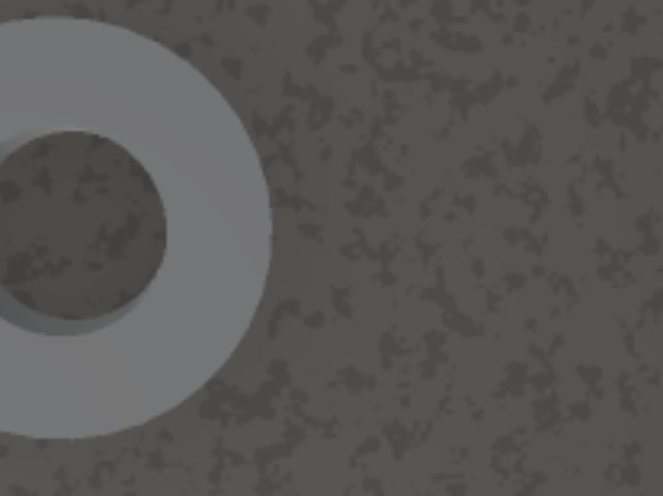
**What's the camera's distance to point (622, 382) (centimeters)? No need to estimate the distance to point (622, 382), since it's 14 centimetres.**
14 centimetres

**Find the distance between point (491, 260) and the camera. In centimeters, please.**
14 centimetres

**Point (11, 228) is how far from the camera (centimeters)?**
13 centimetres

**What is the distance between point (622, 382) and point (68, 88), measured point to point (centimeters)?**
8 centimetres

